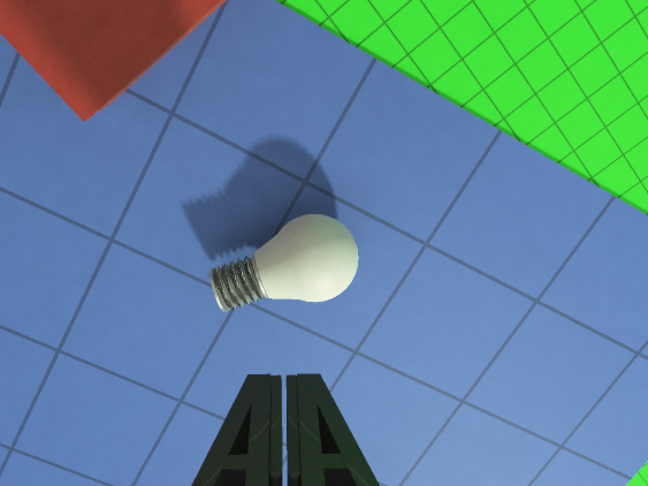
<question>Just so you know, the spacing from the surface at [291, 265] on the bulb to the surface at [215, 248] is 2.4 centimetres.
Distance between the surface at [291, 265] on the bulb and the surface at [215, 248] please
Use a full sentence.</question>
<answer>Going straight from the surface at [291, 265] on the bulb to the surface at [215, 248] covers 2.4 centimetres.</answer>
